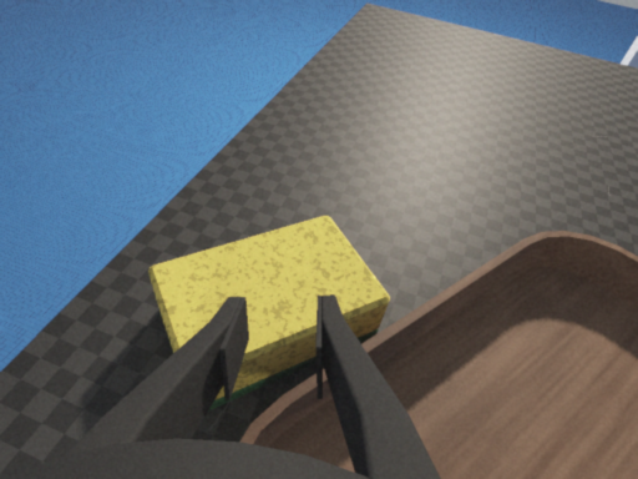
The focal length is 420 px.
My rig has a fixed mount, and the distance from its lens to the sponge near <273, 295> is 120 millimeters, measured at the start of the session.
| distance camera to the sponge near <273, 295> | 120 millimeters |
